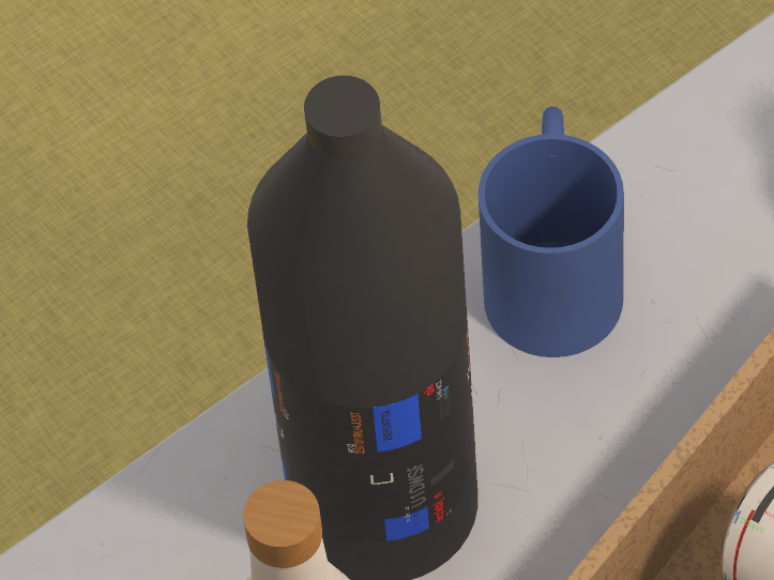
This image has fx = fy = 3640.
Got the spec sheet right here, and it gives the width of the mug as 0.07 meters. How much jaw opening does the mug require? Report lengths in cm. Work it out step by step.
Actual span = 7.0 cm, as given
Answer: 7.0 cm
